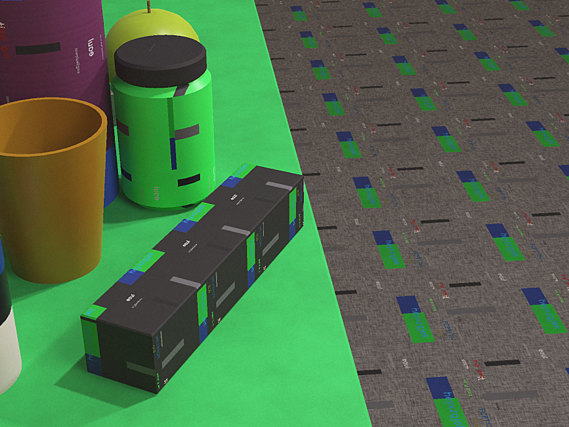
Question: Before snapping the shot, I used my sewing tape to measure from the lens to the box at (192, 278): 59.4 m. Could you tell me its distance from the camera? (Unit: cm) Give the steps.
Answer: 59.4 m can't be right, so I'll go by the picture.
Actual size ≈ 5.7 cm
Edges: (159, 242), (233, 306)
Size in pixels = √((233 - 159)² + (306 - 242)²) = 98 px
Focal length ≈ 1020 px
Depth = focal length · actual size / size in pixels = 1020 · 5.7 / 98 = 59.3 cm
